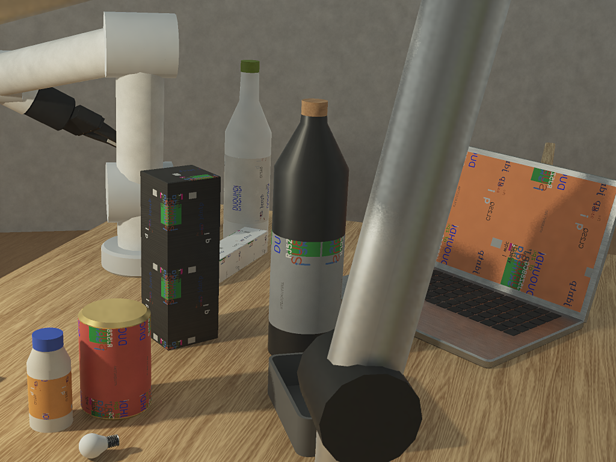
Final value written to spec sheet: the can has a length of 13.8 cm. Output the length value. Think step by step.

Physical size = 13.8 cm (from the question)
Answer: 13.8 cm
